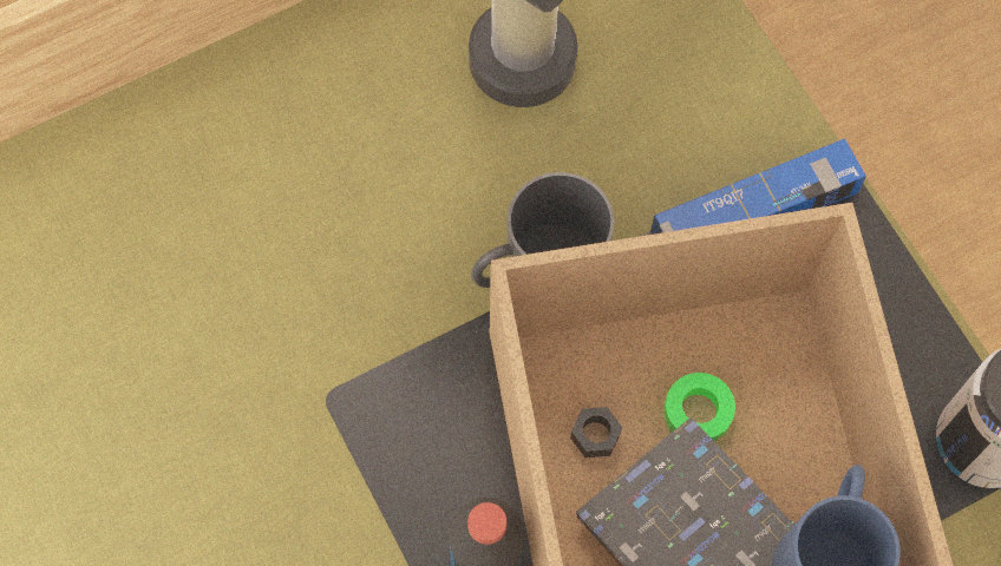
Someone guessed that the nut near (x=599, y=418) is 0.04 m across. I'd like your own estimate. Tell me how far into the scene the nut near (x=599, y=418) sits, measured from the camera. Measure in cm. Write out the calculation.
Physical size: about 4.0 cm
Edge pixels: (575, 422), (617, 441)
Apparent size = sqrt((617 - 575)^2 + (441 - 422)^2) = 46 px
Focal length: about 1740 px
Depth = focal length * physical size / apparent size = 1740 * 4.0 / 46 = 151.3 cm
